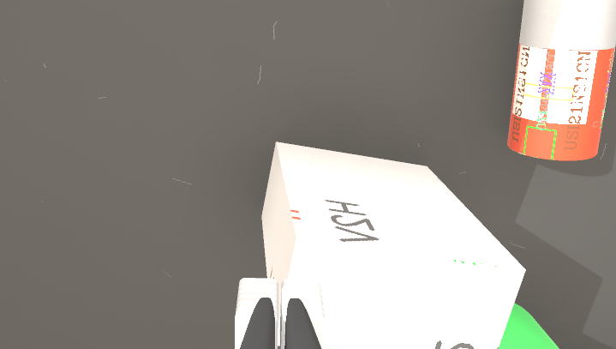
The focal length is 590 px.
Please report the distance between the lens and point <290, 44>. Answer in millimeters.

229 mm

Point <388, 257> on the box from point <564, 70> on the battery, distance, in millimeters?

105 mm

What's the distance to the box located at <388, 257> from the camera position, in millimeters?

159 mm

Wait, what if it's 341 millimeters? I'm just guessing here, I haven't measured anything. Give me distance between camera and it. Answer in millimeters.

159 mm

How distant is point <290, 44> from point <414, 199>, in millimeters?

77 mm

